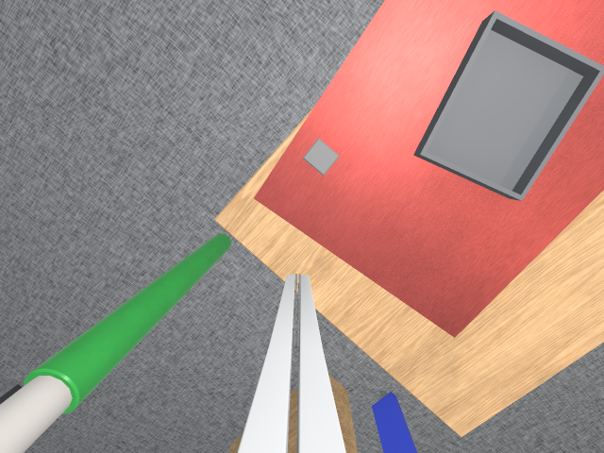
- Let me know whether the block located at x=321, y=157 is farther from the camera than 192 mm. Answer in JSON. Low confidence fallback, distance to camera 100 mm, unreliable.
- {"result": true}
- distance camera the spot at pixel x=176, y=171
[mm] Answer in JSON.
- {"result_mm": 1120}
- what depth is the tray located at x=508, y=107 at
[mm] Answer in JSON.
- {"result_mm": 303}
